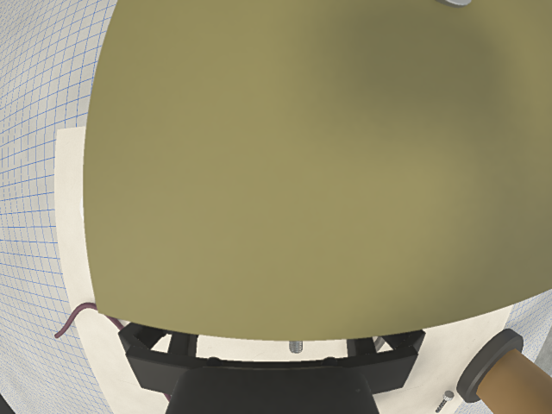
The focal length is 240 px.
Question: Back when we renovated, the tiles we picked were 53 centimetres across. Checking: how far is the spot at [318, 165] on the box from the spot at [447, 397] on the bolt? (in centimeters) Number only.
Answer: 27.1

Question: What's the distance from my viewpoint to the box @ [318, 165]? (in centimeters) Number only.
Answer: 3.5

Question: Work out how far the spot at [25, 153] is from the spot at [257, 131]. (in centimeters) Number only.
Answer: 19.4

